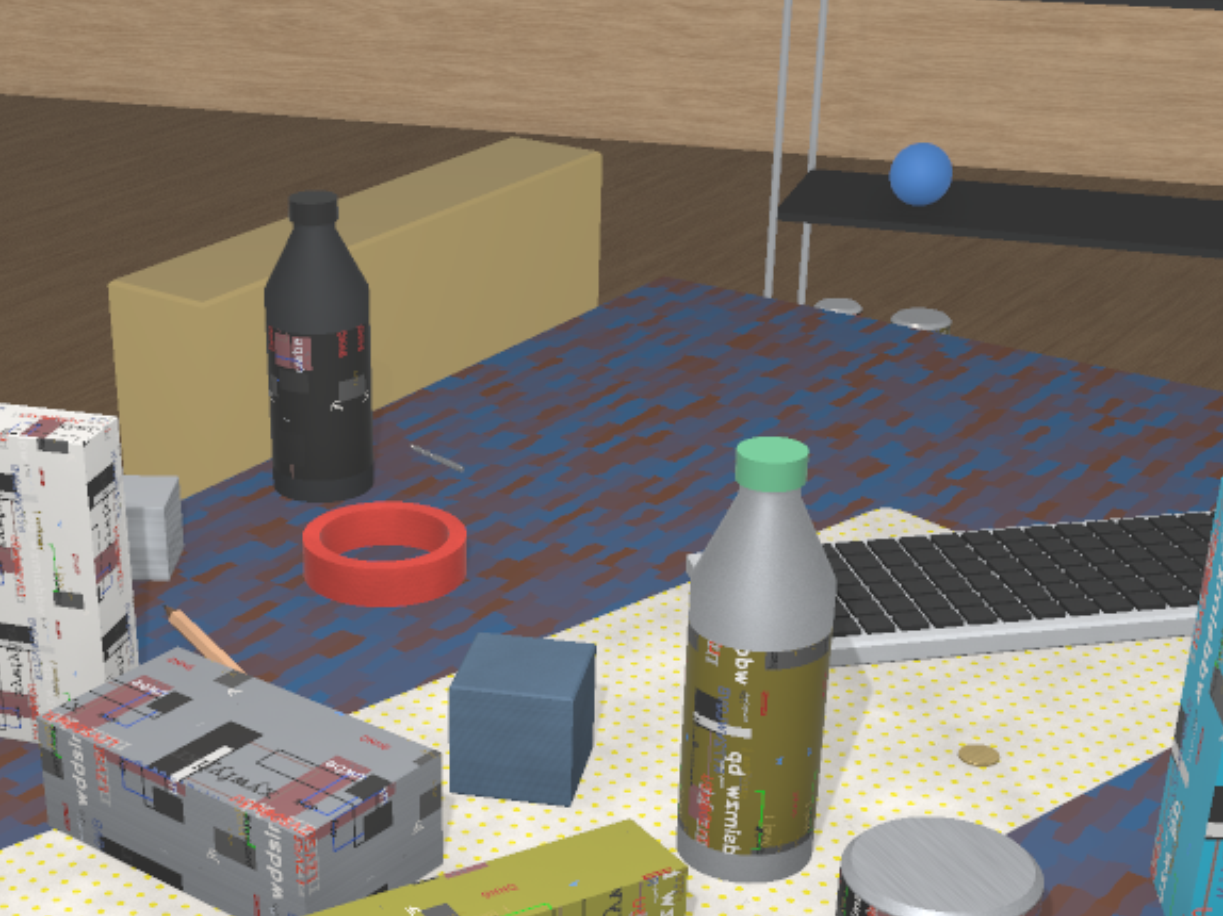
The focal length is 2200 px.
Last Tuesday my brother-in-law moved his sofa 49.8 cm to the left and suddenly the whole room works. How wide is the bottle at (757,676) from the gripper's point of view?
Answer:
Around 6 cm, I'd say.
